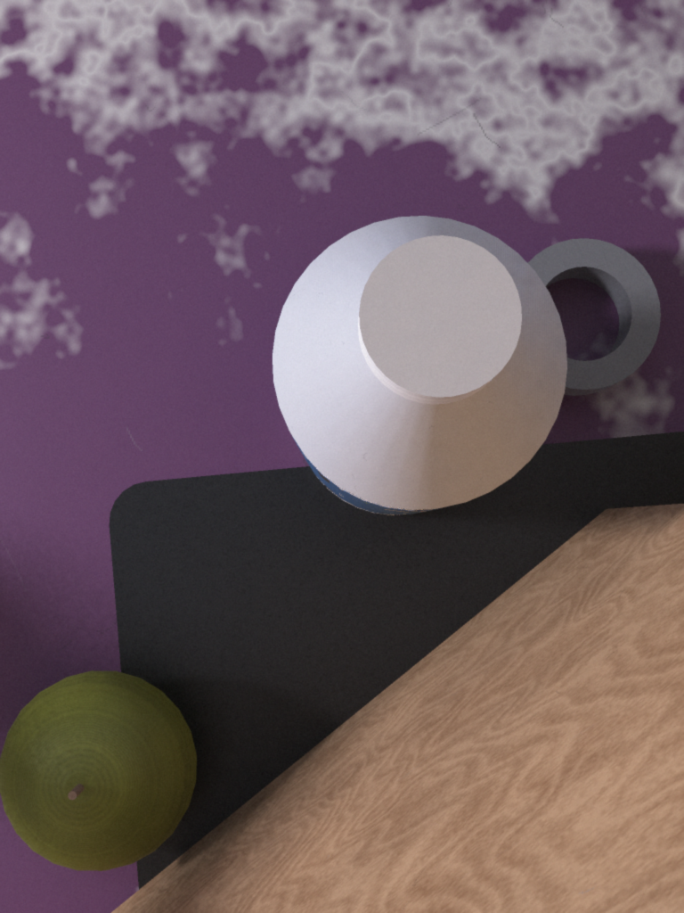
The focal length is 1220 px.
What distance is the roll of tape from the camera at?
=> about 41.3 cm
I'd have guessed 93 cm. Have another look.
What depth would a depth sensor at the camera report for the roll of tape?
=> about 41.3 cm
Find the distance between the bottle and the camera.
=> about 22.4 cm
